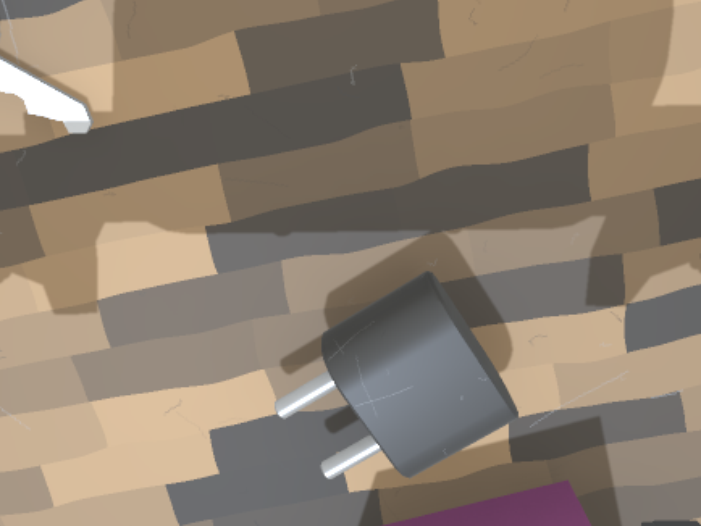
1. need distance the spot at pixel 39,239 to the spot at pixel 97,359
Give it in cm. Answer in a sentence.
The segment joining the spot at pixel 39,239 and the spot at pixel 97,359 has a length of 3.1 centimeters.
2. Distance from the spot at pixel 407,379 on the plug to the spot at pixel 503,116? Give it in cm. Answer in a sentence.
In the real scene, the spot at pixel 407,379 on the plug and the spot at pixel 503,116 are separated by 5.9 centimeters, point to point.
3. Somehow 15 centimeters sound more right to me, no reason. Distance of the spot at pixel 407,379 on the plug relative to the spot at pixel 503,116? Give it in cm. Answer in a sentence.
The 3D distance between the spot at pixel 407,379 on the plug and the spot at pixel 503,116 comes to 5.9 centimeters.
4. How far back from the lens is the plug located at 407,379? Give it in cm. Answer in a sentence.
Measured from the camera, the plug located at 407,379 is 16.5 centimeters away.
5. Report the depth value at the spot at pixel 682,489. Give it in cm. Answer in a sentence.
The distance from the camera to the spot at pixel 682,489 is 20.5 centimeters.
